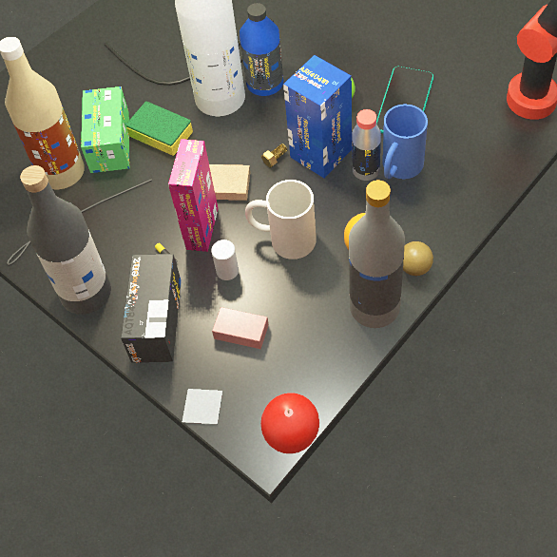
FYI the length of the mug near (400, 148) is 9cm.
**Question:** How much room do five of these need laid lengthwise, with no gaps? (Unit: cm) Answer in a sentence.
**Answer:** It works out to 45cm.

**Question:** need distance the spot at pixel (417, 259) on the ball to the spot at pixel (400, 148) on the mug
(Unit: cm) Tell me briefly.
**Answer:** Straight line: 14cm.

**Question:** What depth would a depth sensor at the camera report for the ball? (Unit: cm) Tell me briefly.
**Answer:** 108cm.

